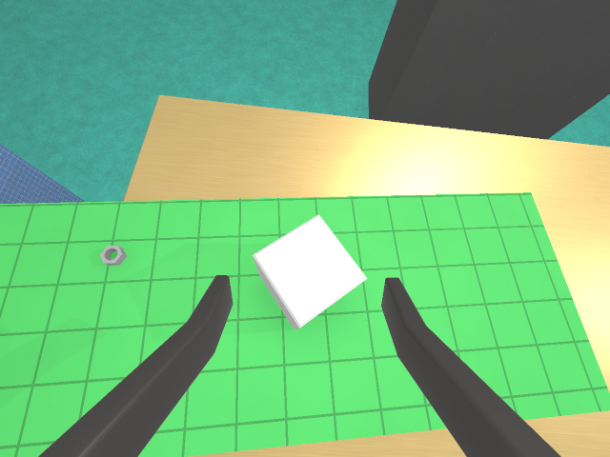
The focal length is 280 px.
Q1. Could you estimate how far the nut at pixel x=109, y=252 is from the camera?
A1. 25.1 centimetres

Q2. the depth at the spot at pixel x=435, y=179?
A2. 31.6 centimetres

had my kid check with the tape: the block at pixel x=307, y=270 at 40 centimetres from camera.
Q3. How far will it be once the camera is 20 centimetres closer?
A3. 20 centimetres

